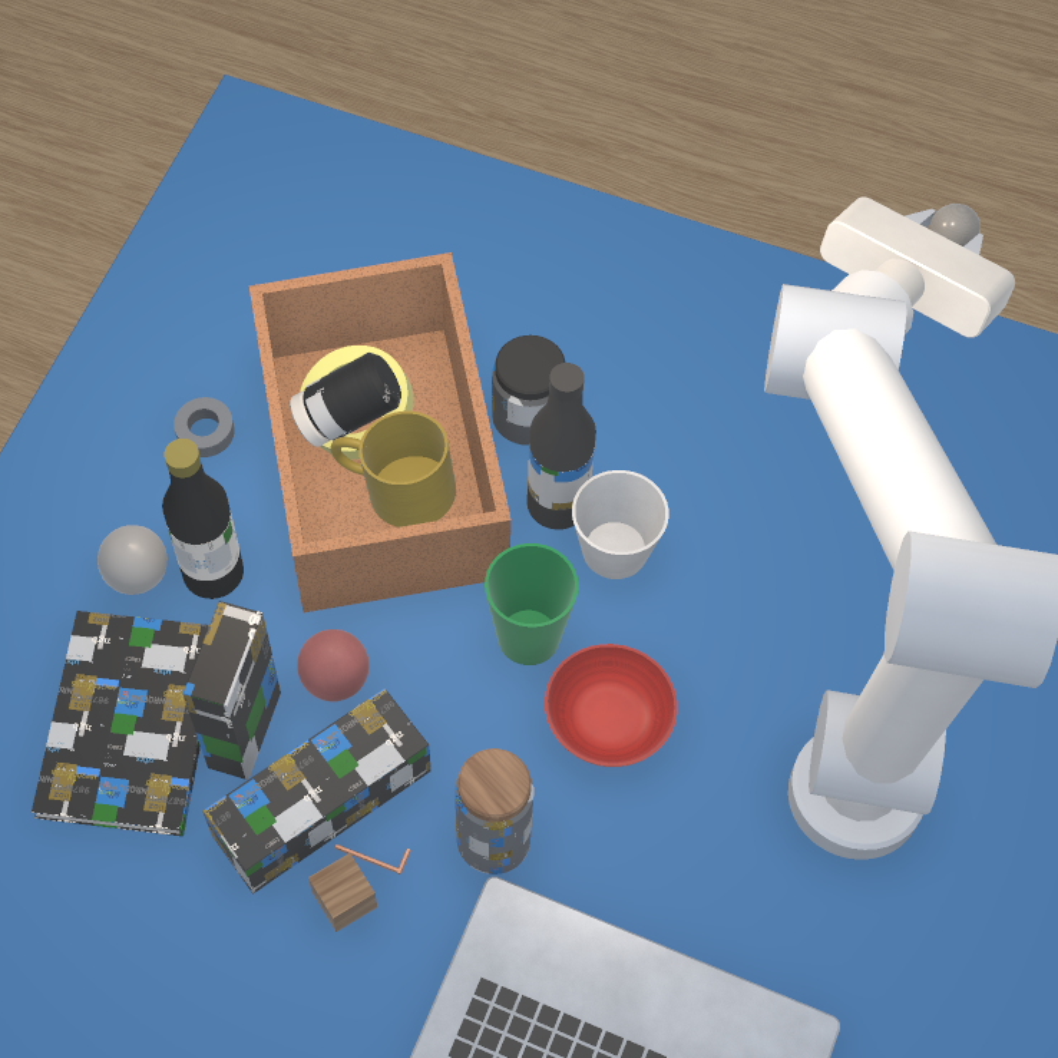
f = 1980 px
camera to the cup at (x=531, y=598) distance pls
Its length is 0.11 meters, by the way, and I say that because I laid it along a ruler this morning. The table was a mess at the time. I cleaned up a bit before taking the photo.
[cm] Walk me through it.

Physical size ≈ 11.0 cm, as given
Edge pixels: (531, 544), (531, 664)
Apparent size = 664 − 544 = 120 px
Distance = focal length × physical size / apparent size = 1980 × 11.0 / 120 = 181.5 cm
